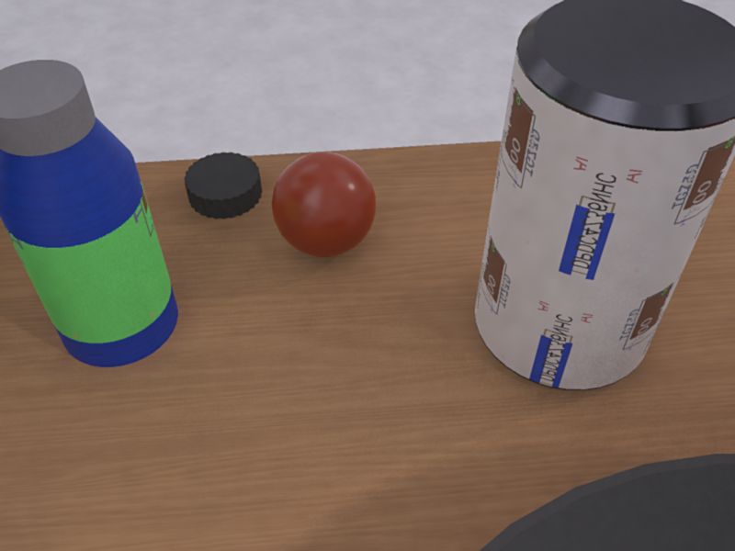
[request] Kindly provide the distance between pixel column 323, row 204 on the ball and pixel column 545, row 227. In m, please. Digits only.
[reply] 0.097
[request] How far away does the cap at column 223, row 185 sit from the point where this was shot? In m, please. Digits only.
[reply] 0.333
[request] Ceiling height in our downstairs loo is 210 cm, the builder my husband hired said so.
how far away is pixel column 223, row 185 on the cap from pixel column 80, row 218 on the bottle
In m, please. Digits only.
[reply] 0.11
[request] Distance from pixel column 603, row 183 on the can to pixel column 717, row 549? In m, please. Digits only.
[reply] 0.108
